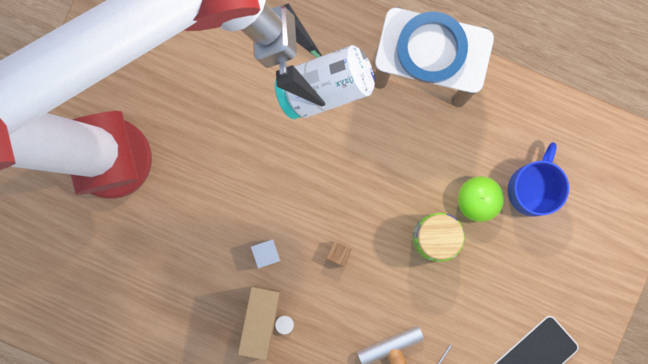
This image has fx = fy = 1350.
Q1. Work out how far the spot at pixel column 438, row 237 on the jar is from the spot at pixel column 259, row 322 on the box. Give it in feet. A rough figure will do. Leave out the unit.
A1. 1

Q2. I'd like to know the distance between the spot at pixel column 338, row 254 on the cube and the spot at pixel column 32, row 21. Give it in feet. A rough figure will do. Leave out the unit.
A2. 4

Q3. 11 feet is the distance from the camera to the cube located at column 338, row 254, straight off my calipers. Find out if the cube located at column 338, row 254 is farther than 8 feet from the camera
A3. Yes

